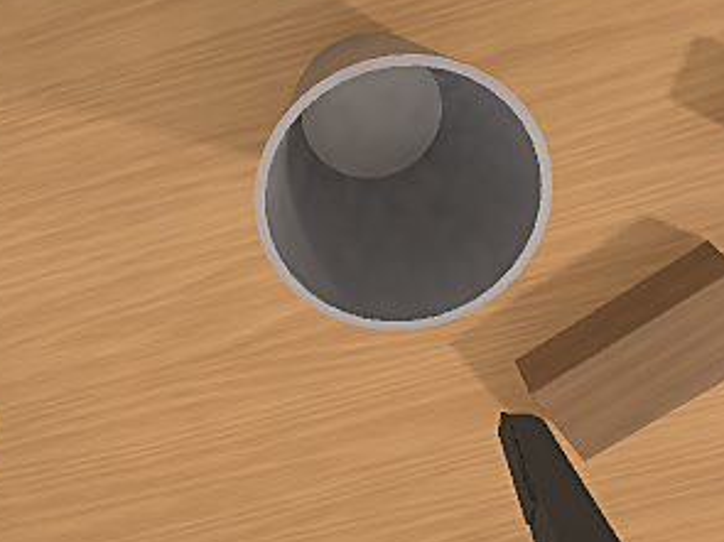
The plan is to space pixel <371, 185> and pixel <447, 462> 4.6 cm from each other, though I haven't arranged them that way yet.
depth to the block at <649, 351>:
35.5 cm.
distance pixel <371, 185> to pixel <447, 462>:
14.2 cm.
